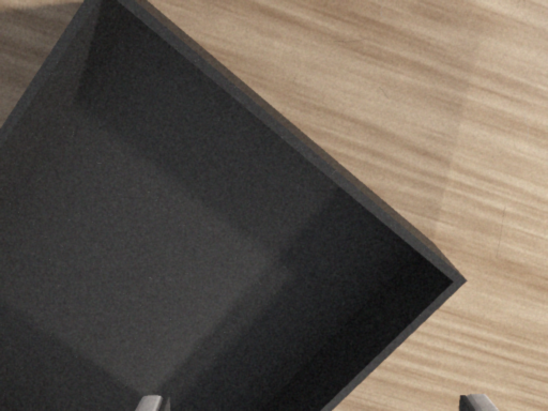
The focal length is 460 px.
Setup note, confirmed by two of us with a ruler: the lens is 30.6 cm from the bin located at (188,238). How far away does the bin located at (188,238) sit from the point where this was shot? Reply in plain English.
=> The bin located at (188,238) is at a depth of 30.6 cm.
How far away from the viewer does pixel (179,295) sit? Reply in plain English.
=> Relative to the camera, pixel (179,295) sits at a depth of 31.8 cm.
